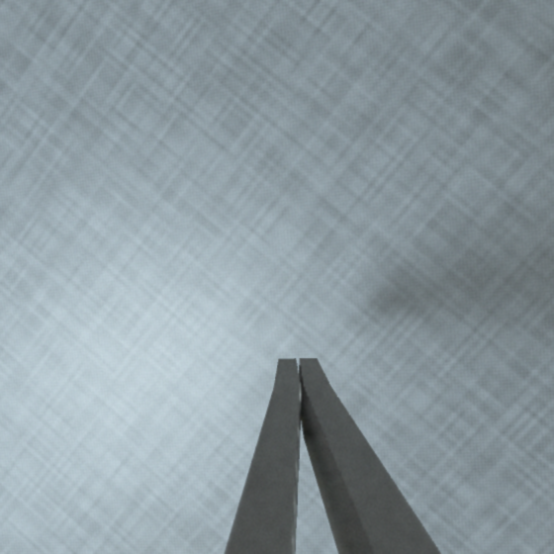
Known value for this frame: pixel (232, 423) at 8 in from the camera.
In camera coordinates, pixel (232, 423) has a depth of 8 in.
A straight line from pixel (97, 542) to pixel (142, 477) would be 2 in long.
